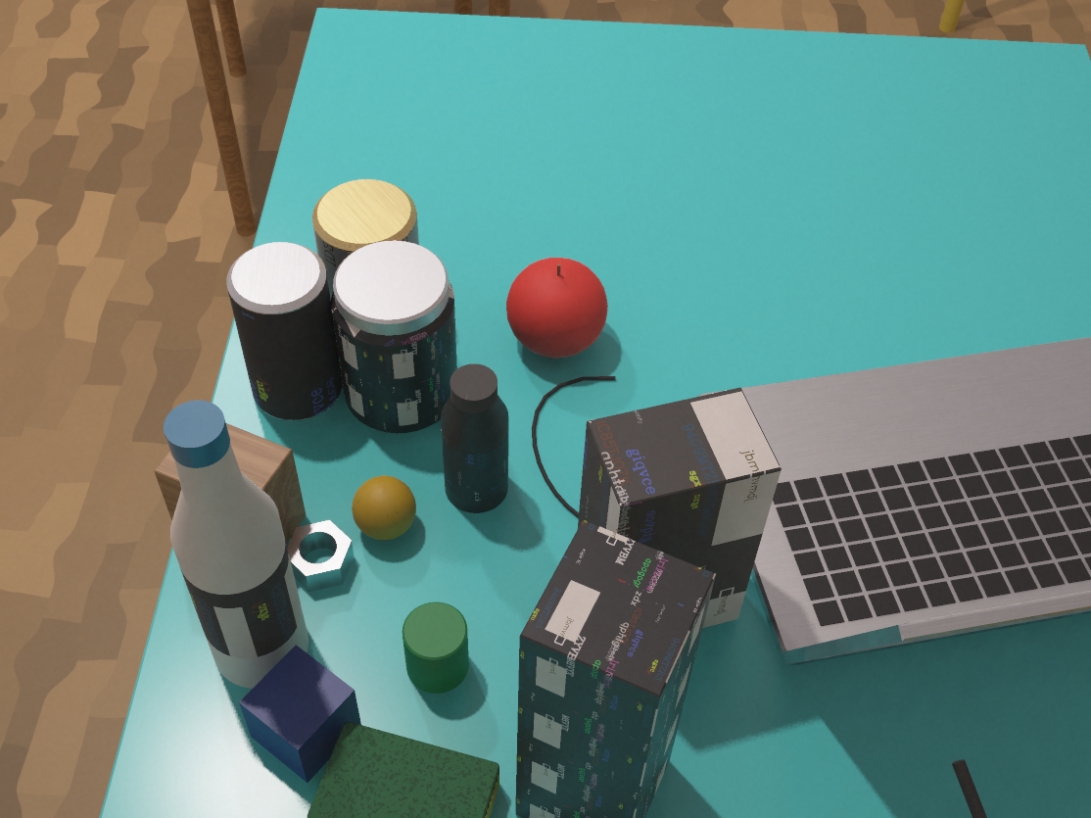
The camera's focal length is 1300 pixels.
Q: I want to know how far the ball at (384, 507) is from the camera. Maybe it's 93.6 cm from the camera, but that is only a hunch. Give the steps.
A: True size ~ 4.2 cm
Edges: (352, 507), (415, 507)
Size in pixels = 415 - 352 = 63 px
Depth = focal length * true size / size in pixels = 1300 * 4.2 / 63 = 86.7 cm
